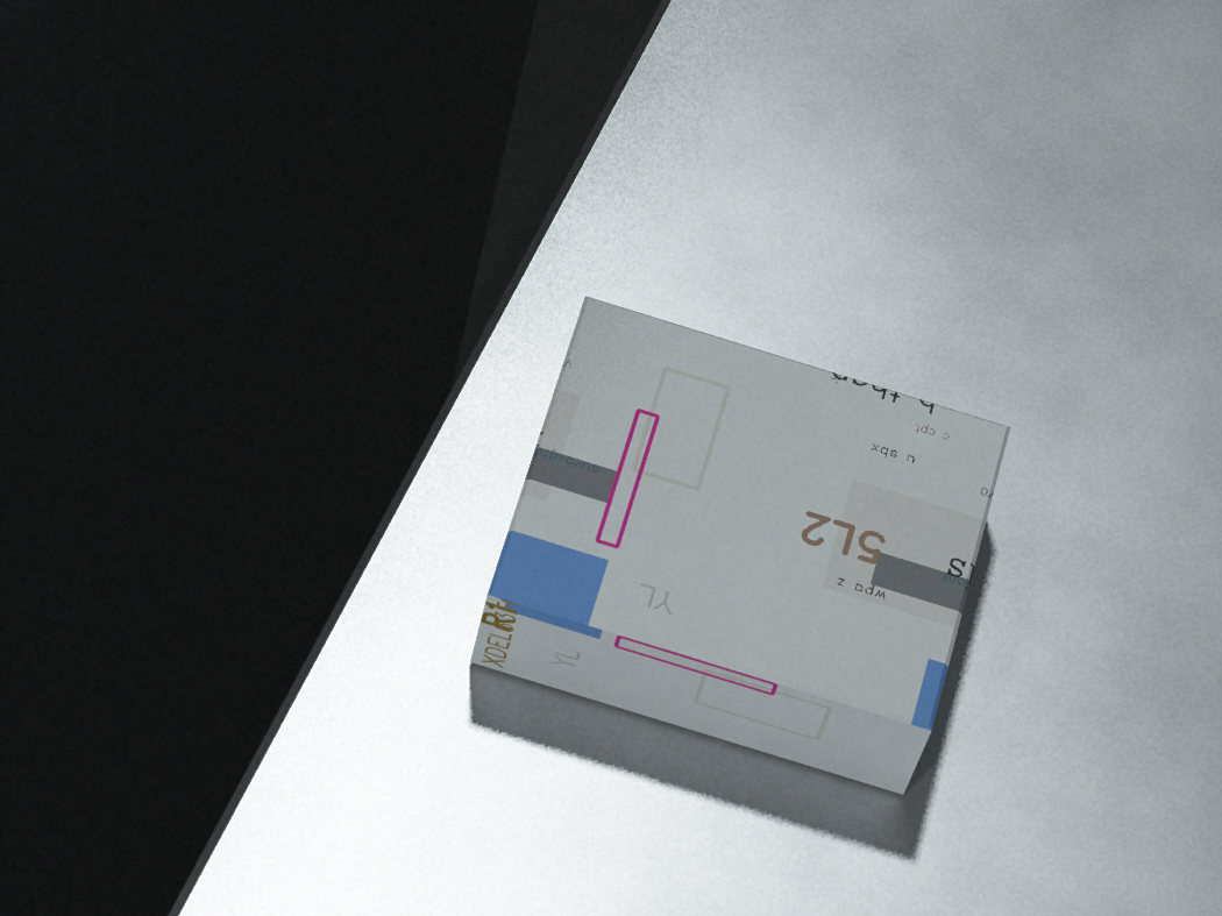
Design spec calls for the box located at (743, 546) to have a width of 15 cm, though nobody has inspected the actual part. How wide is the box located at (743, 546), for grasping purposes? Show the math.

Distance from the camera ≈ 83.7 cm
Edge pixels: (525, 478), (961, 612)
Span in pixels = √((961 - 525)² + (612 - 478)²) = 456 px
Focal length ≈ 4640 px
Real span = distance from the camera · span in pixels / focal length = 83.7 · 456 / 4640 = 8.2 cm
